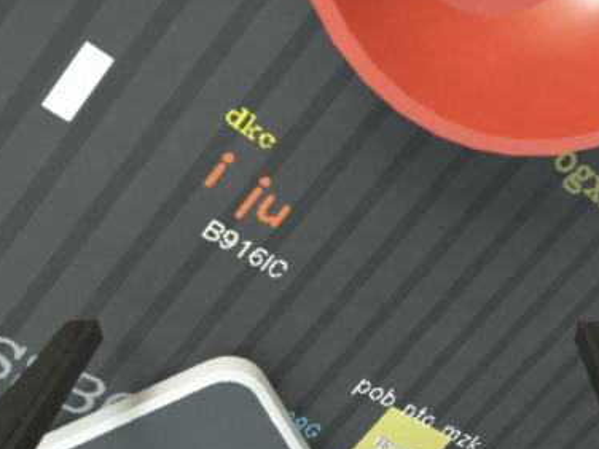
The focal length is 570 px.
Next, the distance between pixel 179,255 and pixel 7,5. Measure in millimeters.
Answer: ~62 millimetres
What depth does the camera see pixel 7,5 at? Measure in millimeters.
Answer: ~114 millimetres
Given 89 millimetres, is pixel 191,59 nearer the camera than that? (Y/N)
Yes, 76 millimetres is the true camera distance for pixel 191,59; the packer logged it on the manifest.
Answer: Y
